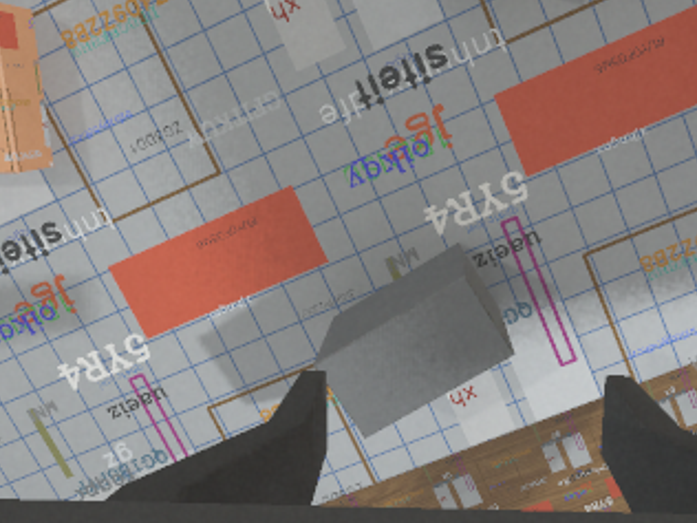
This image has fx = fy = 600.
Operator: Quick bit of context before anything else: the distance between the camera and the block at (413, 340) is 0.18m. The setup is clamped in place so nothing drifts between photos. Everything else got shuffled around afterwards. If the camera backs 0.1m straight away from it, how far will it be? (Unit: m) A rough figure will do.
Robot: 0.28m
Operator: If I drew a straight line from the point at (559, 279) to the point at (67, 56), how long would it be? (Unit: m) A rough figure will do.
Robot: approx. 0.19m
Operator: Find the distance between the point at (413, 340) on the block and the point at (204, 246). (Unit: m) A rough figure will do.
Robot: approx. 0.09m
